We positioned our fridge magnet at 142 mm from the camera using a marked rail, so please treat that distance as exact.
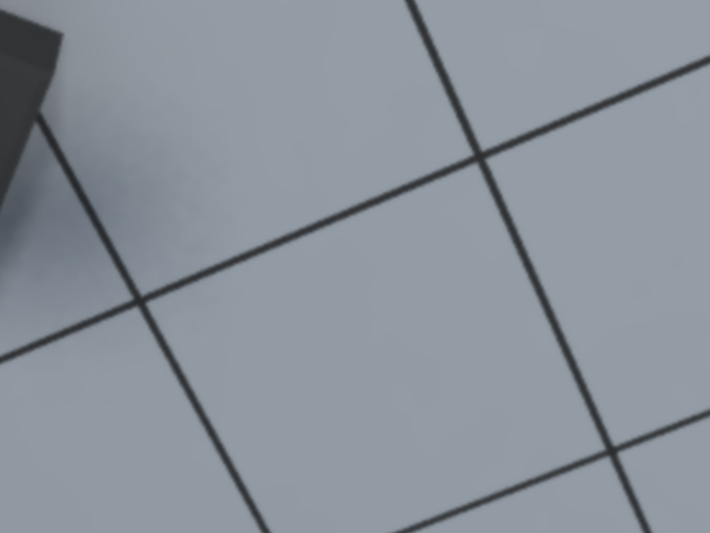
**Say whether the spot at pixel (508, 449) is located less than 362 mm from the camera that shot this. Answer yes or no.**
Yes

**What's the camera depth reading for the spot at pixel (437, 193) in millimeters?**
Roughly 265 mm.

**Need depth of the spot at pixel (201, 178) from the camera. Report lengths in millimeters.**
Roughly 262 mm from the viewpoint.

